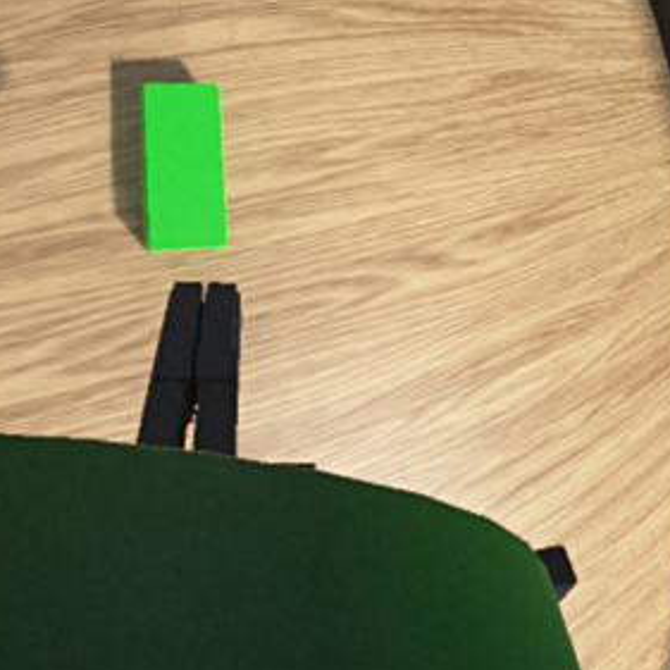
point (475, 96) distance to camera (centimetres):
26
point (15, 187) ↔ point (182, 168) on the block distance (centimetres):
7
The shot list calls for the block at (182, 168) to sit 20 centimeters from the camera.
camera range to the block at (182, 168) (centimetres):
19
